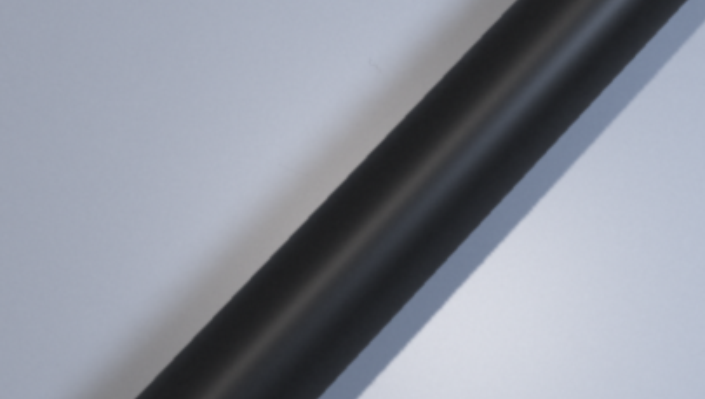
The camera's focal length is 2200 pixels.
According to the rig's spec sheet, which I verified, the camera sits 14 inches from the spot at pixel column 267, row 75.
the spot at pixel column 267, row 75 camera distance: 14 inches
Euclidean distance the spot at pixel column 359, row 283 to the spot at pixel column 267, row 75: 1.9 inches
